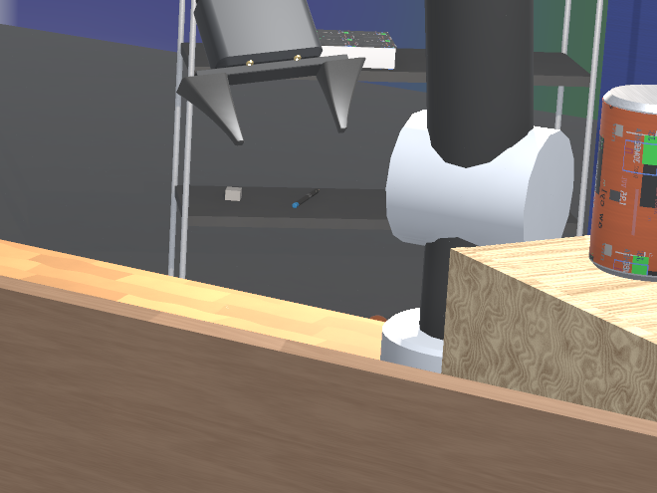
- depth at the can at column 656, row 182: 1.5 metres
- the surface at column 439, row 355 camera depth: 1.92 metres
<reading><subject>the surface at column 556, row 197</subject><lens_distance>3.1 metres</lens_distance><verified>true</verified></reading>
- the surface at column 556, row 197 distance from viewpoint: 3.1 metres
